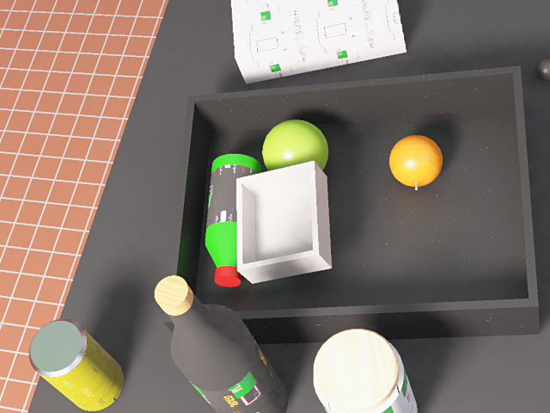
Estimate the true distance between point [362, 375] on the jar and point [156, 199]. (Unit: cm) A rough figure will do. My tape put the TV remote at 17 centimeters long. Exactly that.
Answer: 44
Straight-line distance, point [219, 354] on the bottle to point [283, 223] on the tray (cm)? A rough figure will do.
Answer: 26
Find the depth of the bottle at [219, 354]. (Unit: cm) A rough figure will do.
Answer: 98
